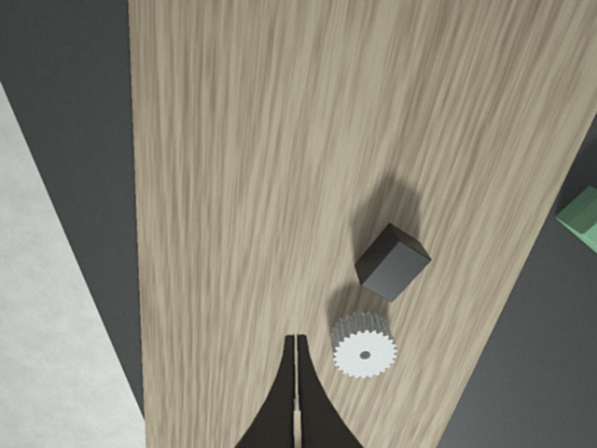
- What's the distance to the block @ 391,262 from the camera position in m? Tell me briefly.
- The depth at the block @ 391,262 is 0.239 metres.
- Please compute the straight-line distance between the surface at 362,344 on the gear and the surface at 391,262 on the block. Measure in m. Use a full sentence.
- The surface at 362,344 on the gear and the surface at 391,262 on the block are 0.073 metres apart.
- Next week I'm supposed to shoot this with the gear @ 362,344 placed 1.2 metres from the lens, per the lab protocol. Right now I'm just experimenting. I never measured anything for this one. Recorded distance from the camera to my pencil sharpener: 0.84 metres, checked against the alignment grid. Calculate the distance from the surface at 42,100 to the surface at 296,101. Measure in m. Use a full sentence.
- The direct distance between the surface at 42,100 and the surface at 296,101 works out to 0.143 metres.
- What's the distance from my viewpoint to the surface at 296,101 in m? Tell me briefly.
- The depth of the surface at 296,101 is 0.218 metres.
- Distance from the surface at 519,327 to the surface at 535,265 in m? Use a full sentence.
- A string stretched from the surface at 535,265 to the surface at 519,327 would measure 0.058 metres.
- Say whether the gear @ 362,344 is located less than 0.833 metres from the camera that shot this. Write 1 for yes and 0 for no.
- 1
